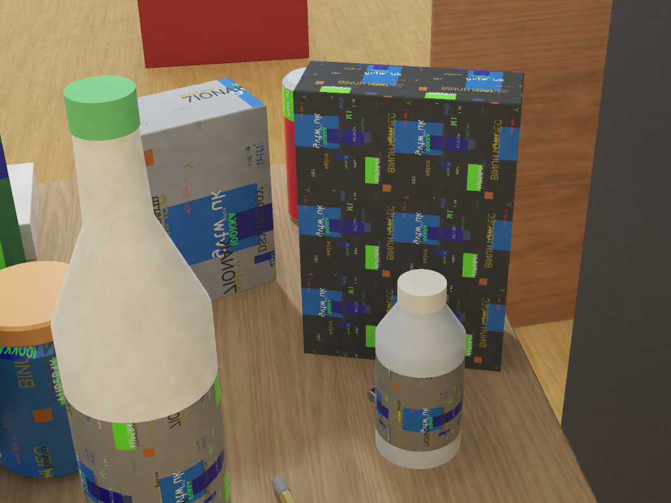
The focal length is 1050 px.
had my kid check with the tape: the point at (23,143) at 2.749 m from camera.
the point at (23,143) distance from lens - 2.749 m
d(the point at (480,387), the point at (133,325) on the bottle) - 0.291 m
